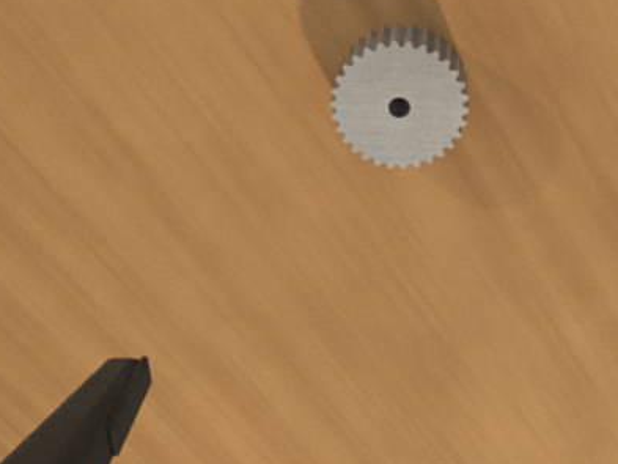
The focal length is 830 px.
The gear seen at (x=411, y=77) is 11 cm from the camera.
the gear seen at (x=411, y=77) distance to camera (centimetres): 11
